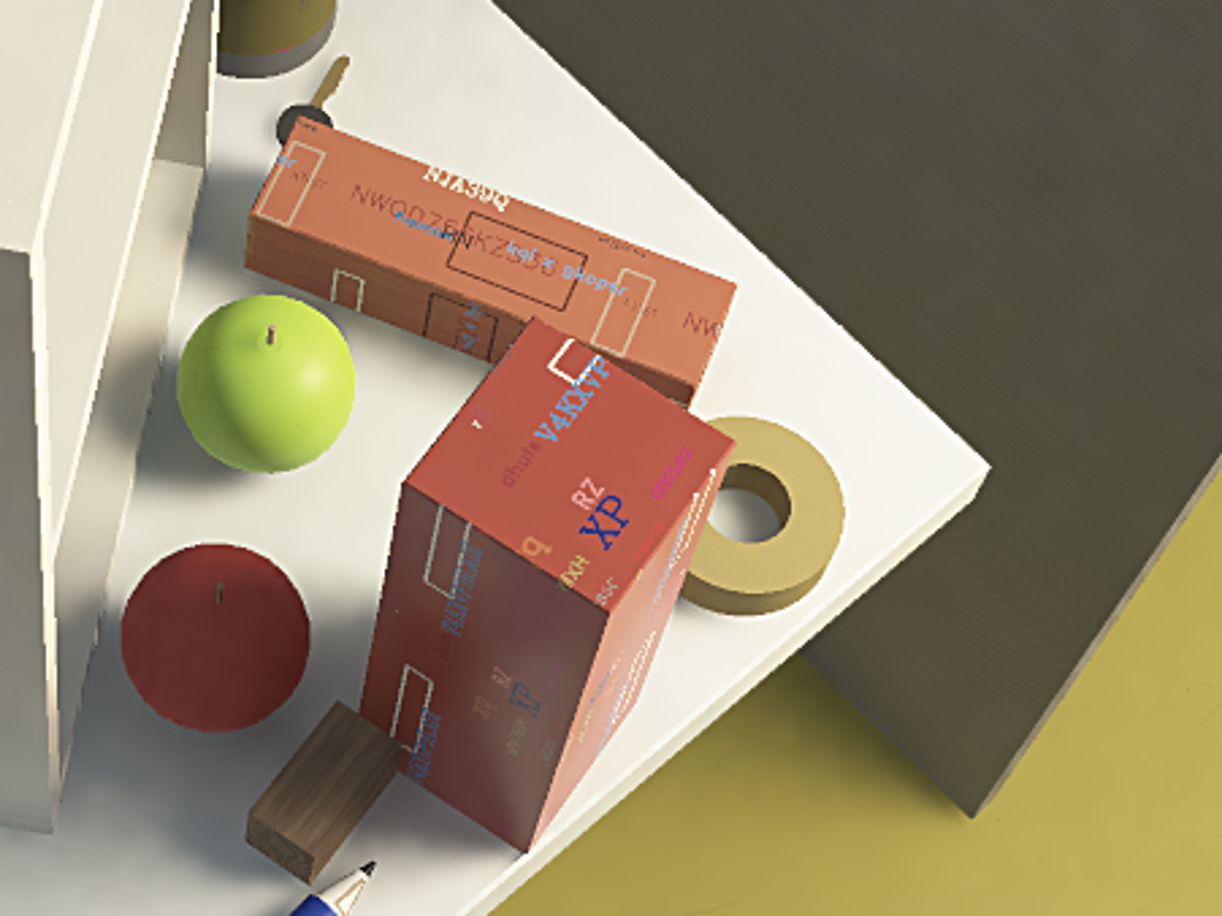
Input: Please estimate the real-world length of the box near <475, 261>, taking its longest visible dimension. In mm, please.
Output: 171
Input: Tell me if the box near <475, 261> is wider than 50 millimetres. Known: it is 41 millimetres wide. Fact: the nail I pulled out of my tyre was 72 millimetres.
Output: no
